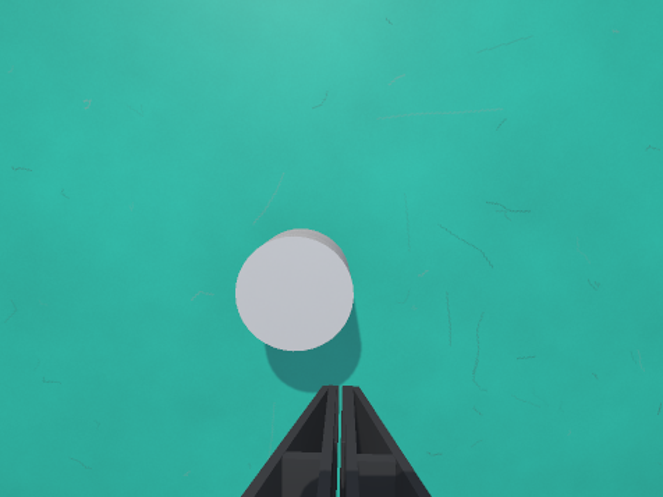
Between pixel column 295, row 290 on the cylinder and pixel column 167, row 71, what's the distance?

Close to 0.094 metres.

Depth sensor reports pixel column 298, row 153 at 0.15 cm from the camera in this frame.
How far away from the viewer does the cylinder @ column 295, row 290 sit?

Looks like 0.125 metres.

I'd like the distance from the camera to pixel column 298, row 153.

That 0.15 cm doesn't fit this picture. I'd estimate 0.146 metres.

